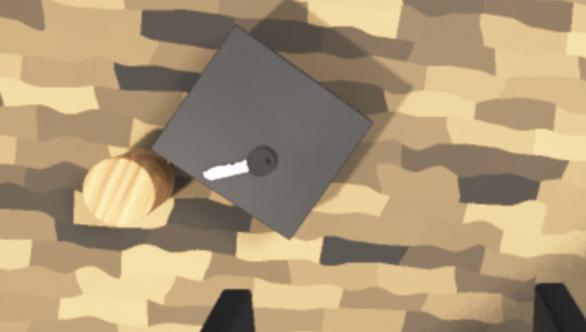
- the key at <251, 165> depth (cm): 40.8
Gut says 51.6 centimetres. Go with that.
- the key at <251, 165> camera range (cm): 40.8
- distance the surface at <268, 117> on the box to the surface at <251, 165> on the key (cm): 3.4
